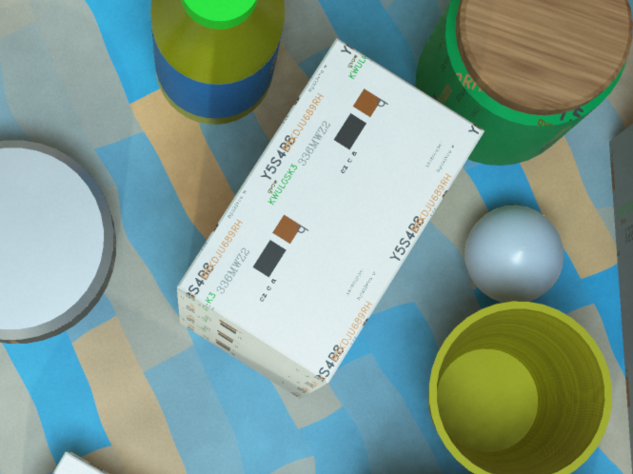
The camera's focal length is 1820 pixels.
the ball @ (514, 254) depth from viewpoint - 77.2 centimetres
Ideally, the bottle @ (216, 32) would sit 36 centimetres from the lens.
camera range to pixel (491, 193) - 81.8 centimetres
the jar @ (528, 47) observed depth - 70 centimetres
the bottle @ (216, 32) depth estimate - 68.8 centimetres
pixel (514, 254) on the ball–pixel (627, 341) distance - 7.3 centimetres
